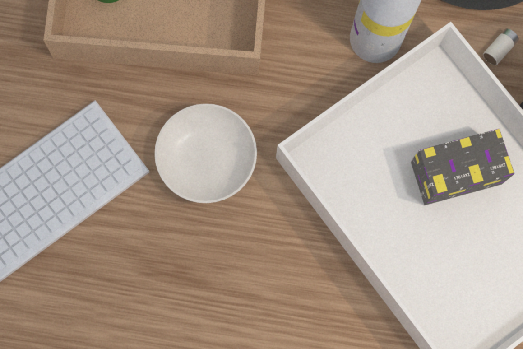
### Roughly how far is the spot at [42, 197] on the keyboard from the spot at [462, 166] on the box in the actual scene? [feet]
1.9

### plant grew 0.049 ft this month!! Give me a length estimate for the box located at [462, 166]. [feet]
0.4

